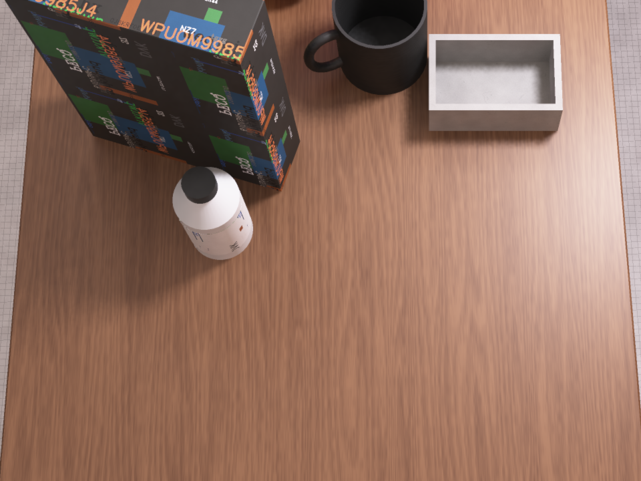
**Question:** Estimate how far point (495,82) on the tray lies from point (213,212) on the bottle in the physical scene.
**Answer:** Point (213,212) on the bottle and point (495,82) on the tray are 12.8in apart.

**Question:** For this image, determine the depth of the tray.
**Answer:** The depth of the tray is 48.3in.

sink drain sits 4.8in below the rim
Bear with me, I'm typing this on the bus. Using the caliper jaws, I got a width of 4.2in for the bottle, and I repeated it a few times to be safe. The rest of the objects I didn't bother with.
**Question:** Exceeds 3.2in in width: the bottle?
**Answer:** yes

